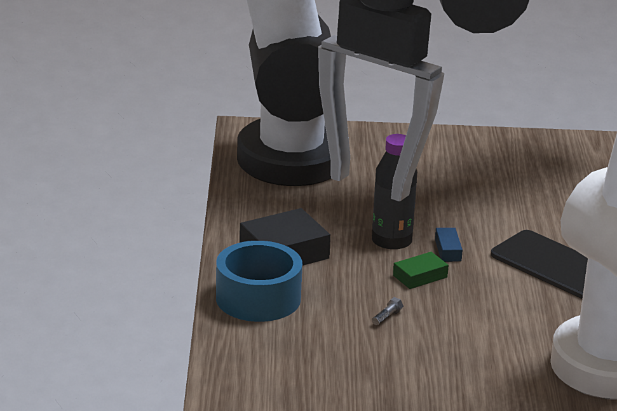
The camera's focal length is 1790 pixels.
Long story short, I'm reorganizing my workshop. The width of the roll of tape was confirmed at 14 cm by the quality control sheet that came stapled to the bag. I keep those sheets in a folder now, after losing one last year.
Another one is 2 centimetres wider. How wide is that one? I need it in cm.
16 centimetres

